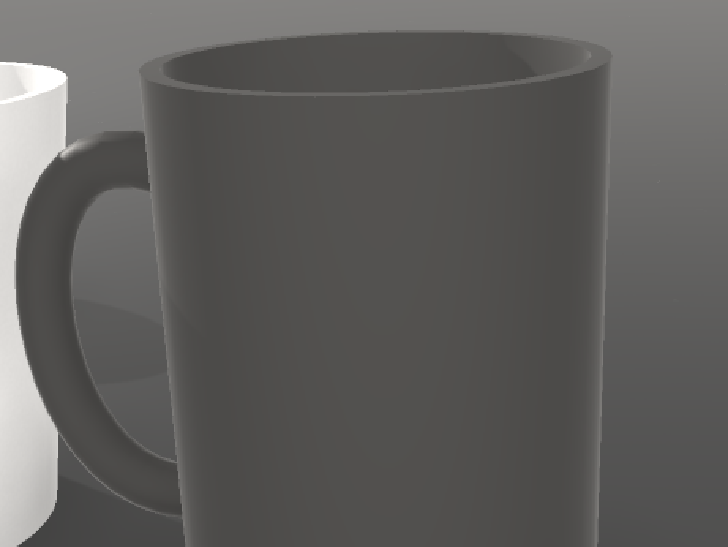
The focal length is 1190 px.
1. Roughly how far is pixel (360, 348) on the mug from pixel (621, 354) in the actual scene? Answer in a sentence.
A string stretched from pixel (360, 348) on the mug to pixel (621, 354) would measure 19.6 cm.
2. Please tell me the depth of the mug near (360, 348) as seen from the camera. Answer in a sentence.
The z-distance from the camera to the mug near (360, 348) is 15.6 cm.
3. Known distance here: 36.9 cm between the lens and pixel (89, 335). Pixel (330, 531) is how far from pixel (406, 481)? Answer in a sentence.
A string stretched from pixel (406, 481) to pixel (330, 531) would measure 1.3 cm.
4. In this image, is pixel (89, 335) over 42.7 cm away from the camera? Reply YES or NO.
NO
